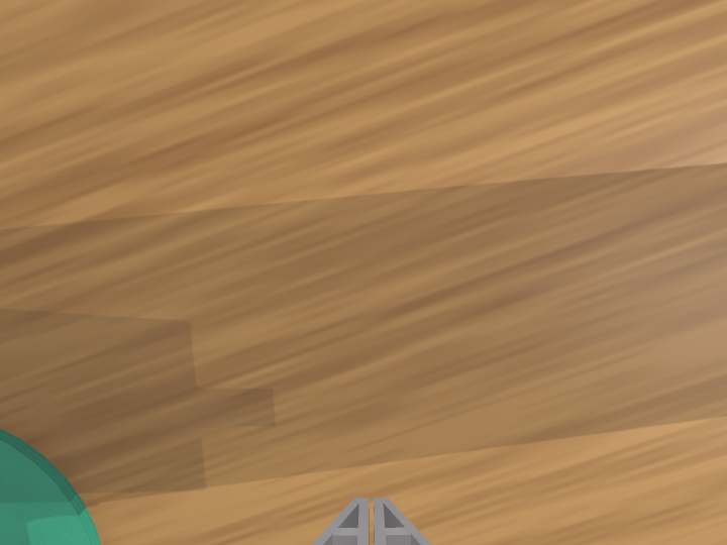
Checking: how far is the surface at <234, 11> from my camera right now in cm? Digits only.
12.5

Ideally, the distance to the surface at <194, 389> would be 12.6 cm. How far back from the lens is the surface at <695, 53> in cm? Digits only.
12.4

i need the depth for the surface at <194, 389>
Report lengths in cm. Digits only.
13.5

